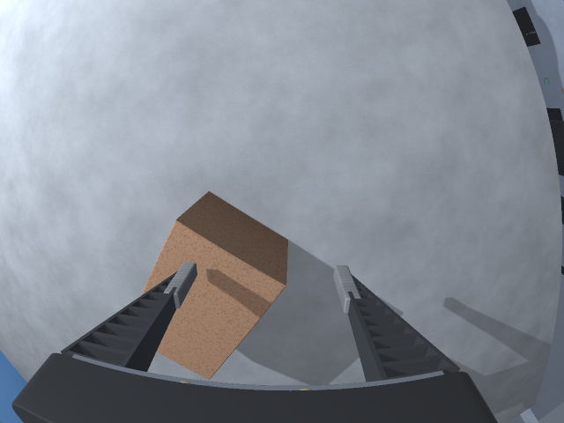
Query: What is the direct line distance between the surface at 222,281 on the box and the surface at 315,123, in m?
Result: 0.133
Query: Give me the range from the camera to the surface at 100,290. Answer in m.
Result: 0.268
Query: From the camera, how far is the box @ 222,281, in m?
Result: 0.171
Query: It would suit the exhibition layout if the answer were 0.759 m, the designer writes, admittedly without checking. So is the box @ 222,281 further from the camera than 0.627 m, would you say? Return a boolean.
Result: false
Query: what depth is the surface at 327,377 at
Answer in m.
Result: 0.292
